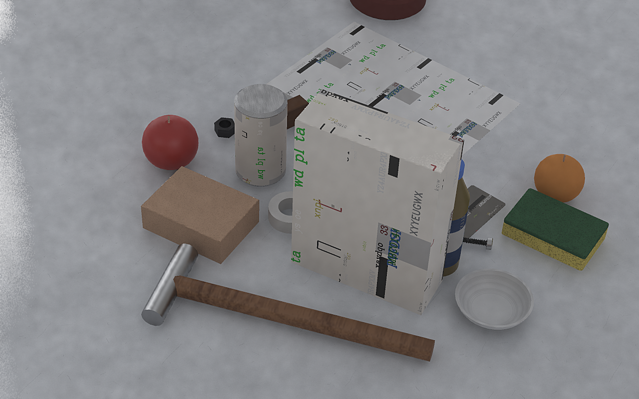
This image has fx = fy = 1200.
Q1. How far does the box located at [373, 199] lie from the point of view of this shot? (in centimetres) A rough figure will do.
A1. The box located at [373, 199] has a depth from the camera of 132 cm.

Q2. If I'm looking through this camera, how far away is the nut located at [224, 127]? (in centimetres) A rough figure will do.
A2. The camera is separated from the nut located at [224, 127] by 163 cm.

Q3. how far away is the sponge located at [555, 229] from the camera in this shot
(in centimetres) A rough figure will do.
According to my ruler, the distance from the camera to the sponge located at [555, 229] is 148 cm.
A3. The camera sees the sponge located at [555, 229] at a depth of 148 cm.

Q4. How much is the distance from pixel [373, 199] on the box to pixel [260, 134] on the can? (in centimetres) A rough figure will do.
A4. The straight-line distance between pixel [373, 199] on the box and pixel [260, 134] on the can is 23 cm.

